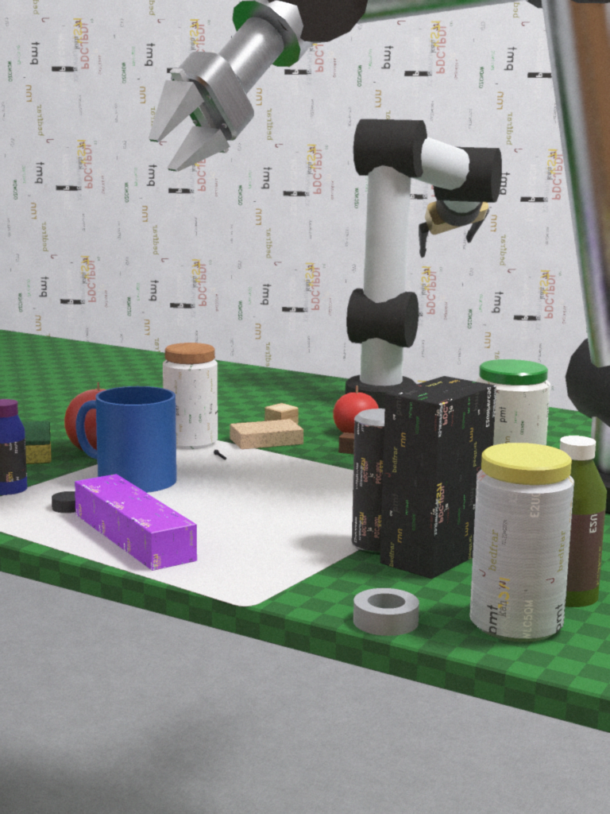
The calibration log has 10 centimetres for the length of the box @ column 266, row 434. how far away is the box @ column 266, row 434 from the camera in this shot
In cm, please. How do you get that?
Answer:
Actual size = 10.0 cm (as stated)
Endpoints: (230, 437), (303, 431)
Apparent size = sqrt((303 - 230)^2 + (437 - 431)^2) = 73 px
Focal length: about 1240 px
Depth = focal length * actual size / apparent size = 1240 * 10.0 / 73 = 169.9 cm
